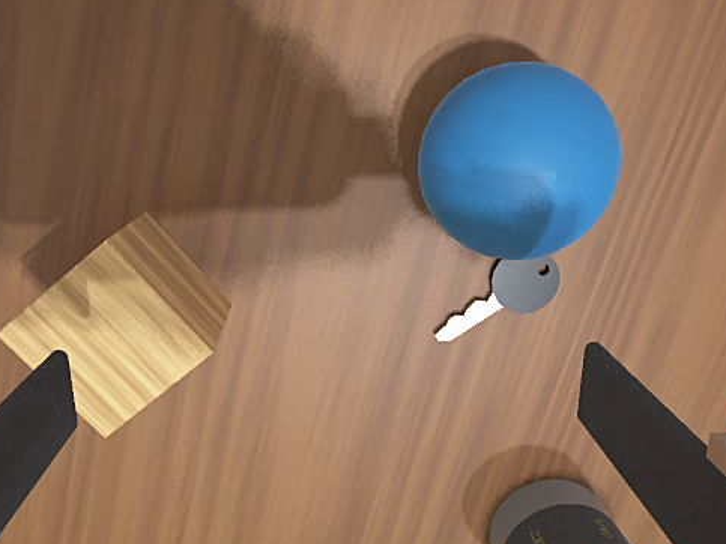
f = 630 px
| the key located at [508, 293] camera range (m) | 0.217 |
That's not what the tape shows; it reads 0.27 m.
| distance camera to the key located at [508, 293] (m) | 0.27 |
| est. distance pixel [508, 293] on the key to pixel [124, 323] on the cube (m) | 0.154 |
